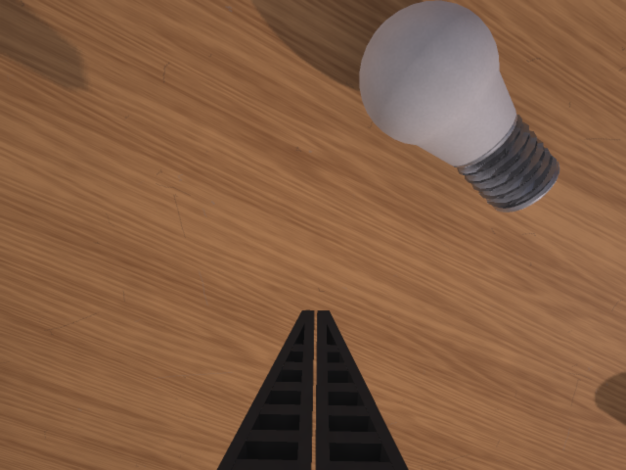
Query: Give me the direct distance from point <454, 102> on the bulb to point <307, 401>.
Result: 8.7cm
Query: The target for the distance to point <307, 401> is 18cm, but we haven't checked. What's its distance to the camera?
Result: 8.8cm
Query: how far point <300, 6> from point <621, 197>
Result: 14.8cm
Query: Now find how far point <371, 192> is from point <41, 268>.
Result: 15.3cm
